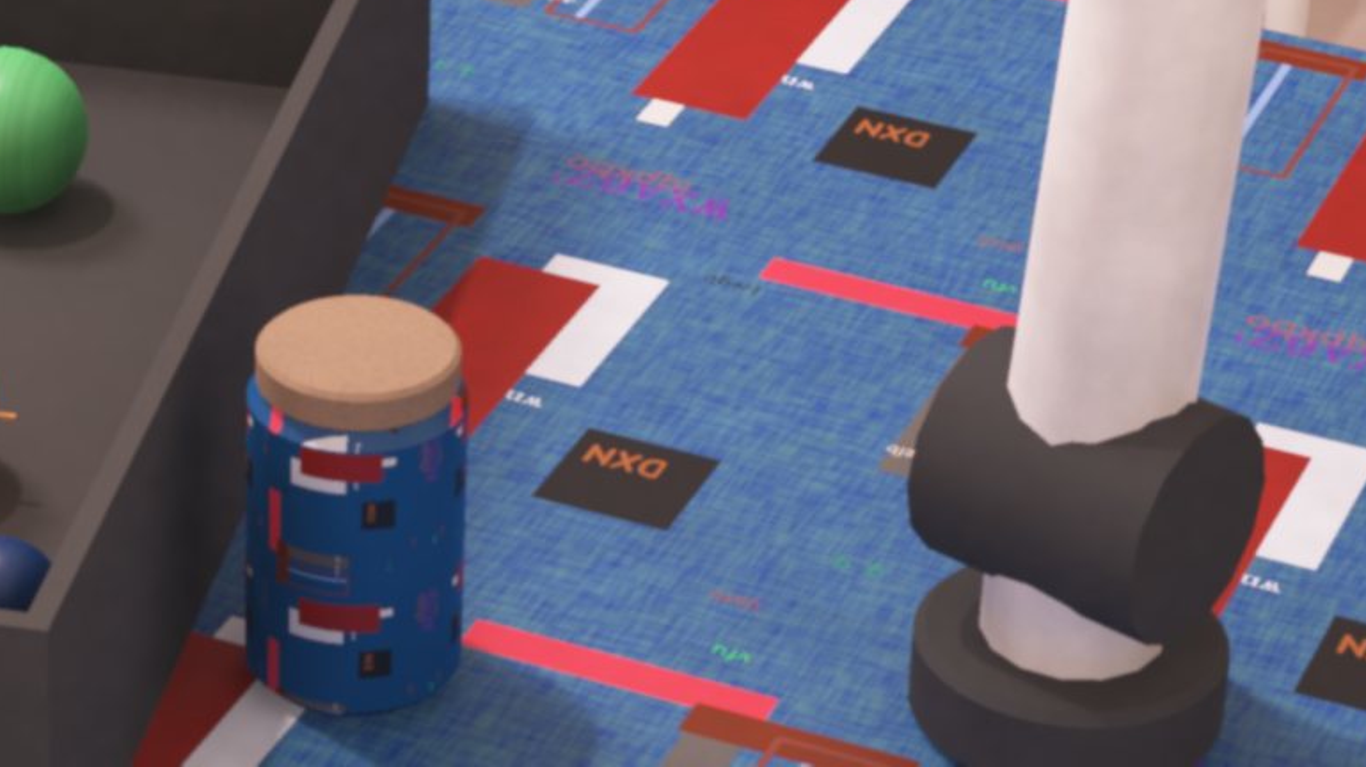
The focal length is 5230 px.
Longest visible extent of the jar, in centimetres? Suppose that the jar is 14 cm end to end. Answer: 14 cm
